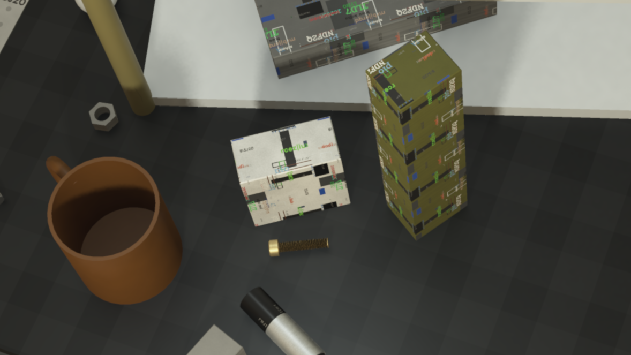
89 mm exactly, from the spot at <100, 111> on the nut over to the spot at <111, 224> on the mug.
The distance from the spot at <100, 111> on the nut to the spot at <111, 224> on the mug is 89 mm.
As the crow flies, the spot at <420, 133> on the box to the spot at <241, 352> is 197 mm.
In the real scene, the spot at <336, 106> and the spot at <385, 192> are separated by 84 mm, point to point.
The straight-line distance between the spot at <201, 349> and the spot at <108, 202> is 127 mm.
